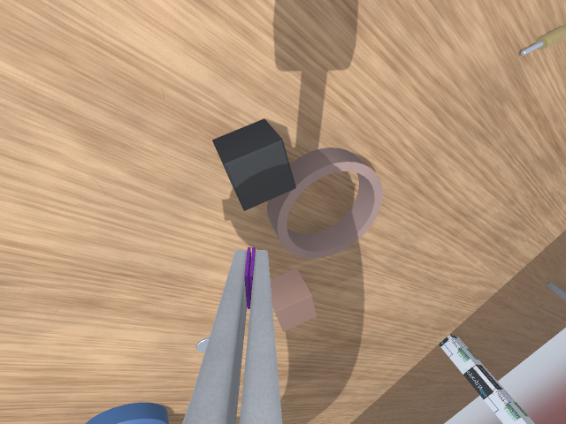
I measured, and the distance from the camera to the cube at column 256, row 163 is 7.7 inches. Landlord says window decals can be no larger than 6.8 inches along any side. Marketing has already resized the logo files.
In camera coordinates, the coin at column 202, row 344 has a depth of 13.1 inches.
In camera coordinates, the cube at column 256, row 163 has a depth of 7.7 inches.
